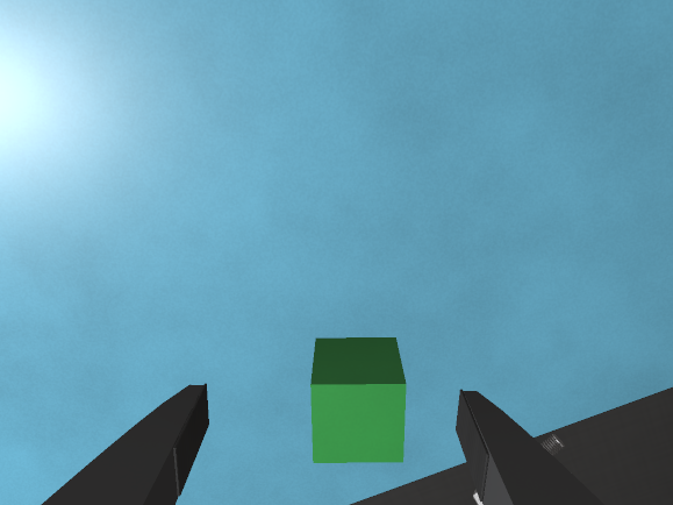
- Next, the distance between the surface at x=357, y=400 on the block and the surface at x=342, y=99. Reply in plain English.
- From the surface at x=357, y=400 on the block to the surface at x=342, y=99 it is 3.2 inches.
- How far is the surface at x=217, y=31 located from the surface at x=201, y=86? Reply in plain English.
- In the real scene, the surface at x=217, y=31 and the surface at x=201, y=86 are separated by 0.6 inches, point to point.
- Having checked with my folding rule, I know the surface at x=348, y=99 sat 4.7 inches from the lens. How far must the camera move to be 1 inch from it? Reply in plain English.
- It works out to 3.7 inches.
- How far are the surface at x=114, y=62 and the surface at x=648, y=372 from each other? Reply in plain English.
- A straight line from the surface at x=114, y=62 to the surface at x=648, y=372 would be 6.7 inches long.
